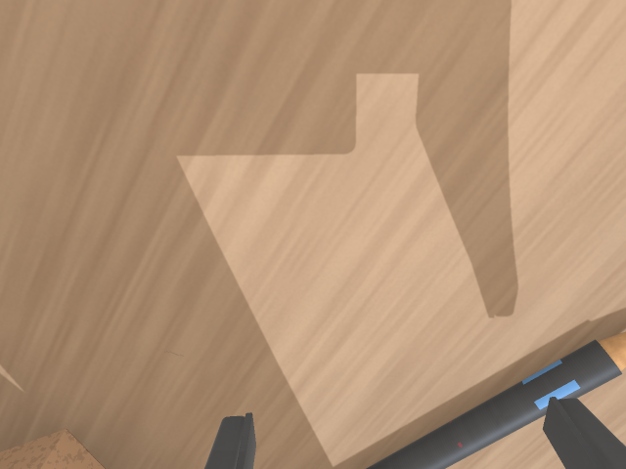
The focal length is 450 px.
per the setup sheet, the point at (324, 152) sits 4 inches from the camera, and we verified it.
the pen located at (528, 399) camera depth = 5 inches
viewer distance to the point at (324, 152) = 4 inches
